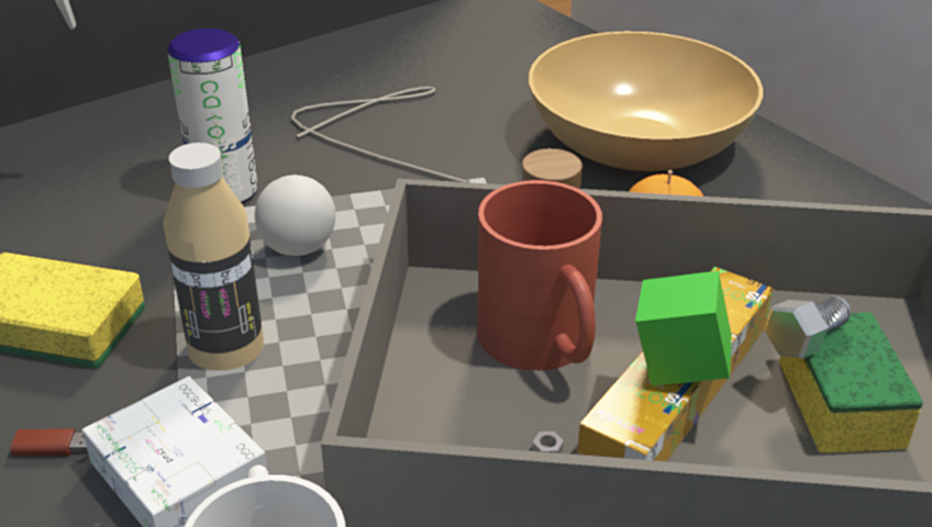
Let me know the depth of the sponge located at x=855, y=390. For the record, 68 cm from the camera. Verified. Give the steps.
Distance from the camera ≈ 68.0 cm (your figure)
Answer: 68.0 cm
